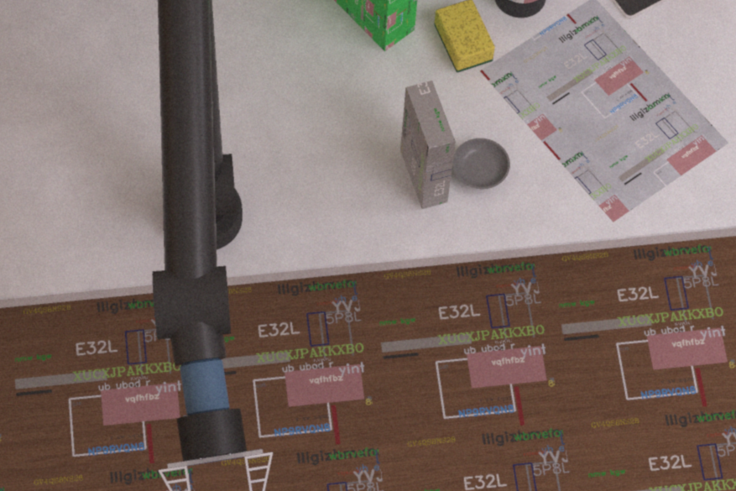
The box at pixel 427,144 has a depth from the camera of 2.95 m.
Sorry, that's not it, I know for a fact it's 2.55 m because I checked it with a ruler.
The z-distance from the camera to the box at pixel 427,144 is 2.55 m.
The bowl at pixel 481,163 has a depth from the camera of 2.71 m.
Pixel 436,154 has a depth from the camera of 2.57 m.
